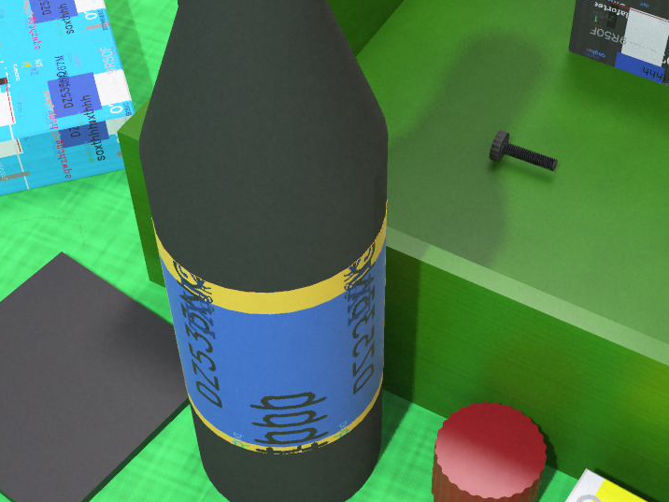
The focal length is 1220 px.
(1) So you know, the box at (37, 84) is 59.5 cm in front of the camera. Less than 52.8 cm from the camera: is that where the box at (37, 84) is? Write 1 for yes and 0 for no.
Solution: 0
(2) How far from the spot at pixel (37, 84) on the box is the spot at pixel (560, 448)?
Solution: 30.4 cm.
